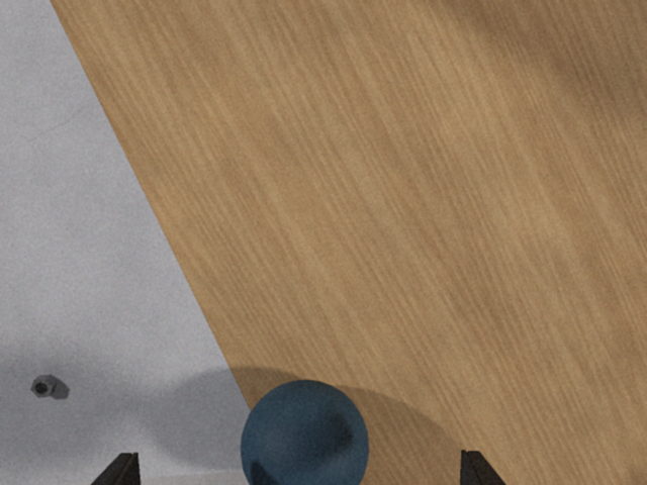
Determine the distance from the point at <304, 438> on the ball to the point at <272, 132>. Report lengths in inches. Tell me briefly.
Somewhere around 5.1 inches.

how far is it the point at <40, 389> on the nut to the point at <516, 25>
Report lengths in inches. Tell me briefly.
Around 10.9 inches.

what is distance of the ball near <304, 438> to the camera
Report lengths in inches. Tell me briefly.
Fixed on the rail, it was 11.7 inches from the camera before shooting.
11.7 inches.

